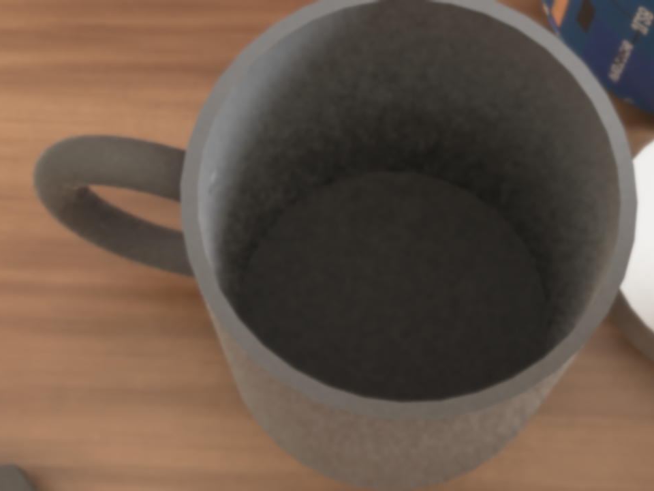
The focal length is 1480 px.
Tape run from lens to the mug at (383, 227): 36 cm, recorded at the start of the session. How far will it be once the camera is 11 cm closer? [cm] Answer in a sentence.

That would be 25 cm.

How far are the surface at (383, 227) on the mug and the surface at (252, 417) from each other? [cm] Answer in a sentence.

A straight line from the surface at (383, 227) on the mug to the surface at (252, 417) would be 5.6 cm long.

